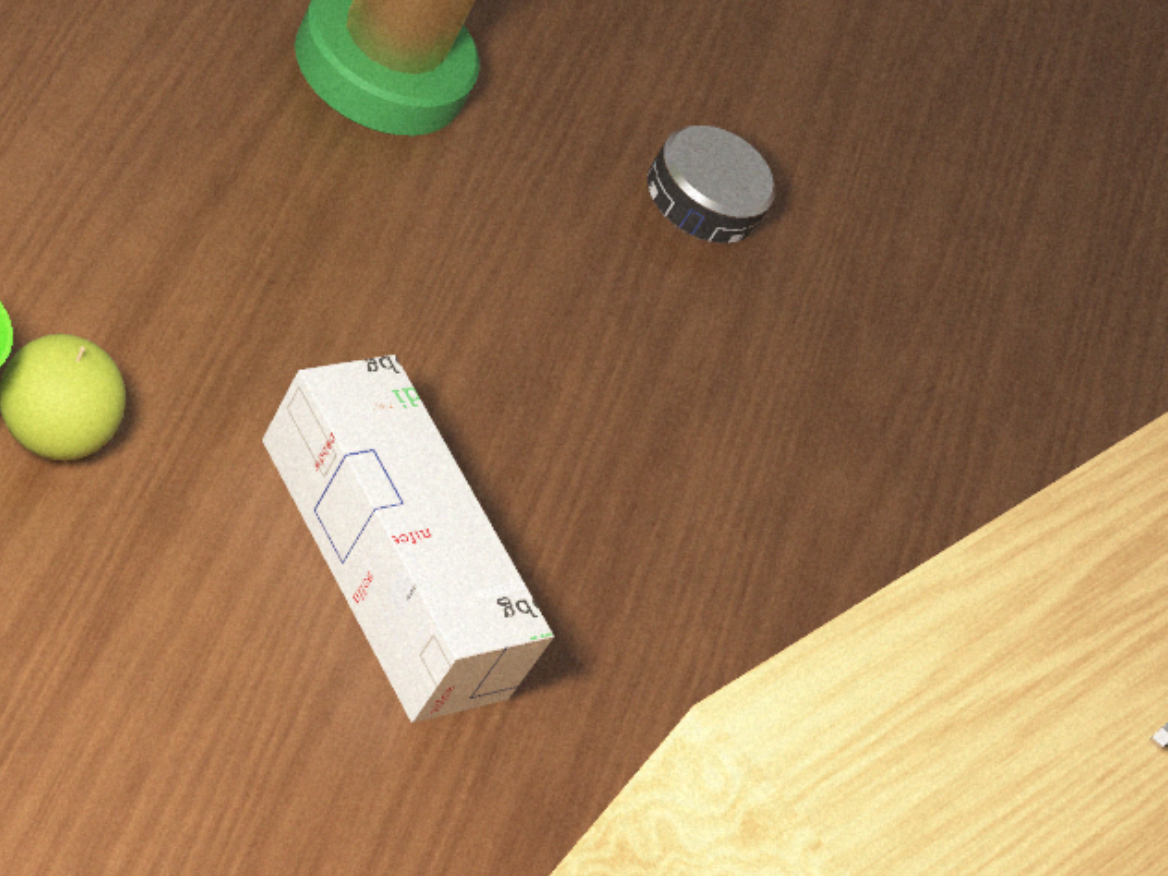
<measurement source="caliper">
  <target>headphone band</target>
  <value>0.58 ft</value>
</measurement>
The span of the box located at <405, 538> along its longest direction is 0.7 ft.
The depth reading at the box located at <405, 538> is 4.8 ft.
